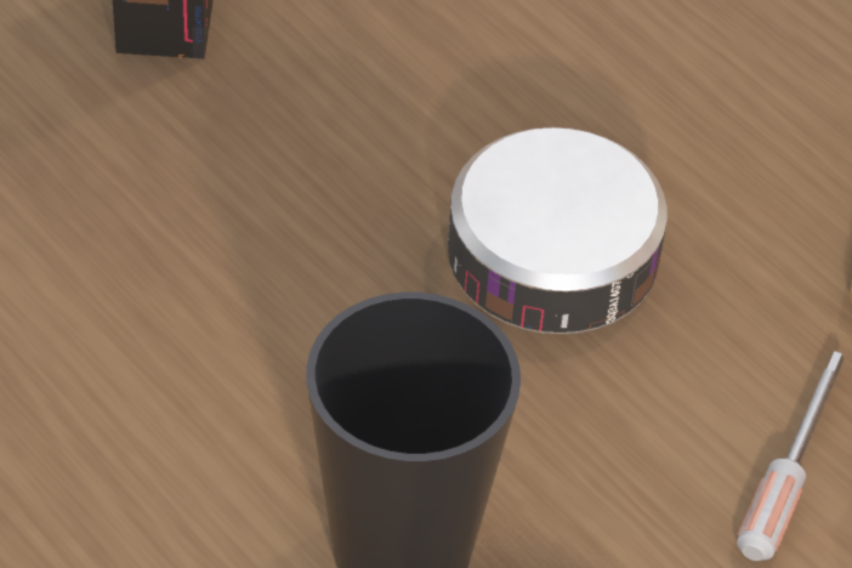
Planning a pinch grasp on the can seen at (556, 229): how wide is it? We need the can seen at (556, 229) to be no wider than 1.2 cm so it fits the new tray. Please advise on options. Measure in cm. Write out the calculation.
Distance ~ 105.1 cm
Opposite edges: (449, 222), (663, 239)
Apparent size = sqrt((663 - 449)**2 + (239 - 222)**2) = 215 px
Focal length ~ 2690 px
True size = distance * apparent size / focal length = 105.1 * 215 / 2690 = 8.4 cm
